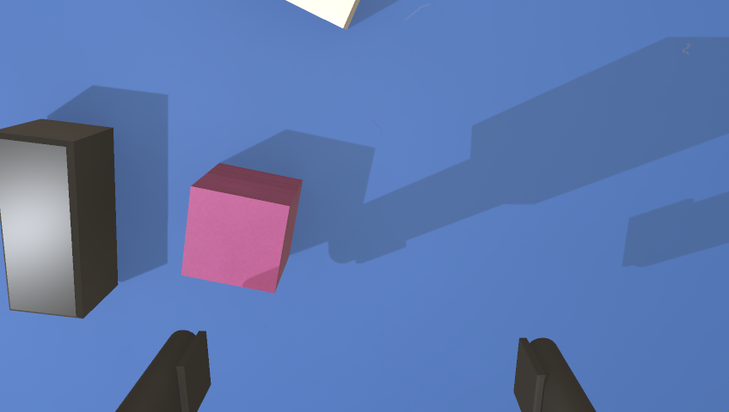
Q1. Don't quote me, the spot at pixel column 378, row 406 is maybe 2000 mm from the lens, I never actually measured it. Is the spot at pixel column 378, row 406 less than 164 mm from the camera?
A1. no

